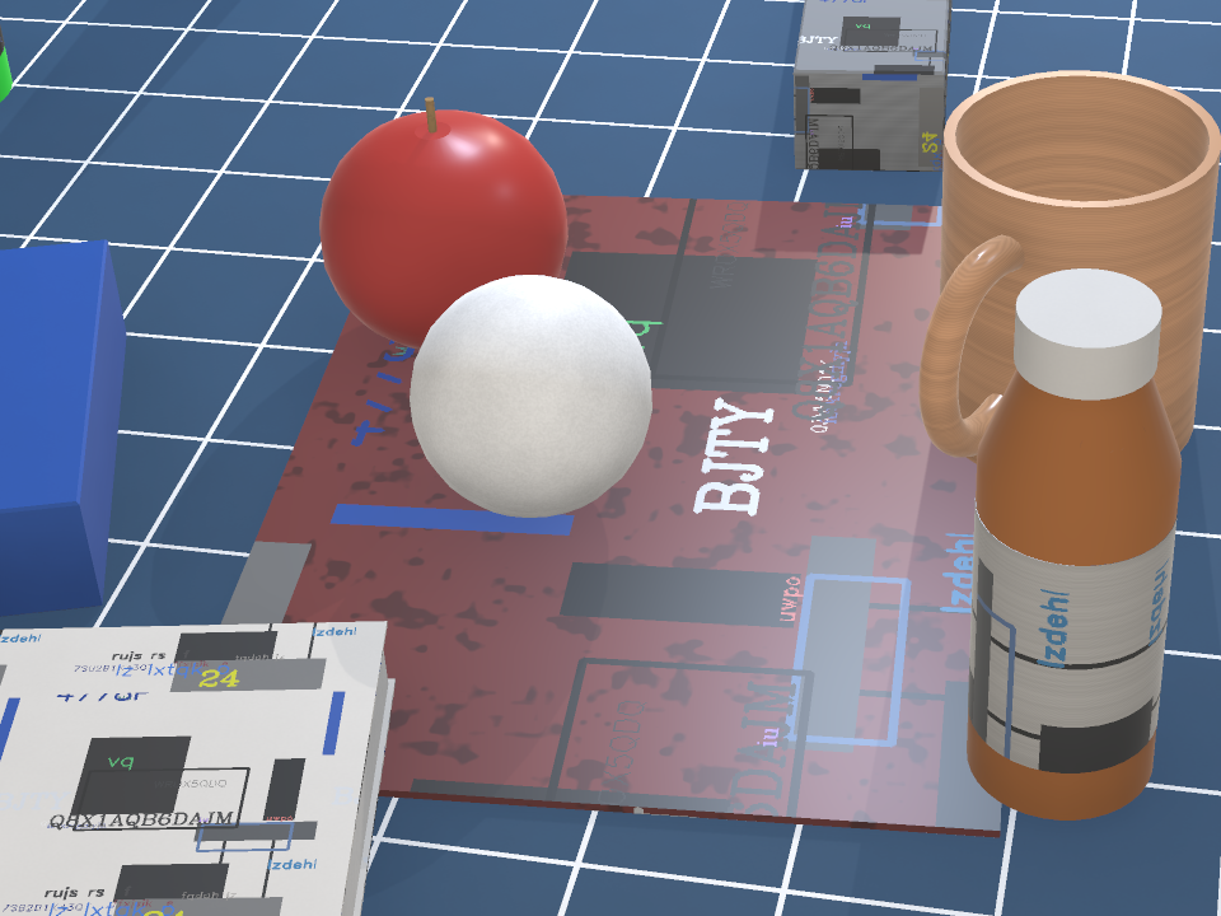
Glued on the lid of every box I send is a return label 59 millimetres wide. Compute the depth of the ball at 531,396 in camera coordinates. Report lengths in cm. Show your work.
Actual size ≈ 6.3 cm
Edge pixels: (410, 396), (651, 396)
Size in the image = 651 - 410 = 241 px
Focal length ≈ 2580 px
Distance from the camera = focal length * actual size / size in the image = 2580 * 6.3 / 241 = 67.4 cm
